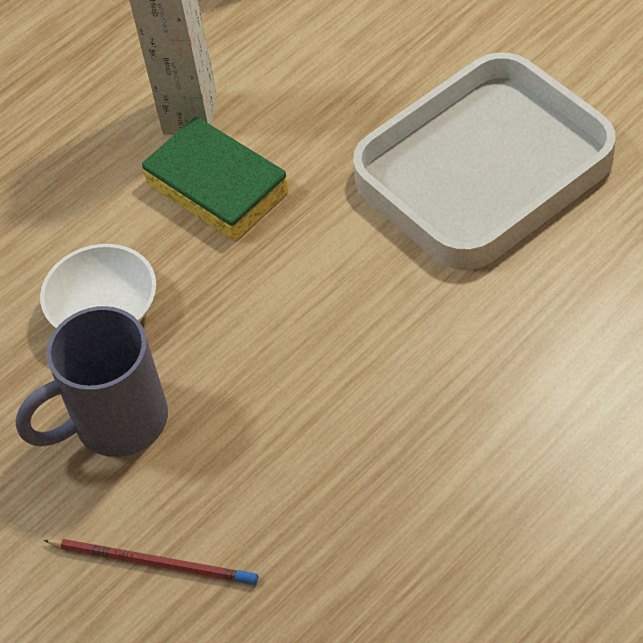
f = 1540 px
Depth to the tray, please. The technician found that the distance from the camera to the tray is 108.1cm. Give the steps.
Depth ≈ 108.1 cm (given)
There's nothing to calculate: the depth is 108.1 cm.
